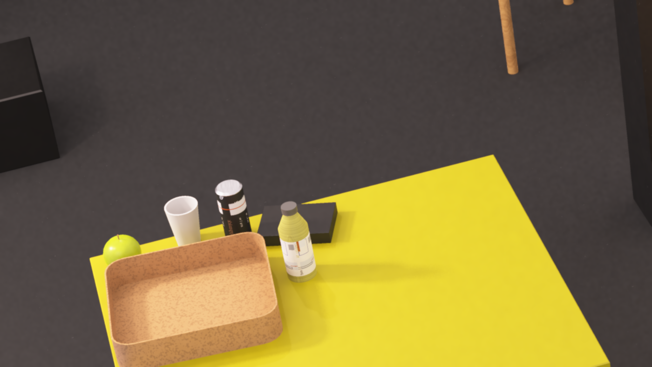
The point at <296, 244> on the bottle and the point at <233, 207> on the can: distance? Roughly 0.2 m in a straight line.
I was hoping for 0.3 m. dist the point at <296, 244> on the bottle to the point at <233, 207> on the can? Just about 0.2 m.
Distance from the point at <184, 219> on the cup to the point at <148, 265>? Looks like 0.1 m.
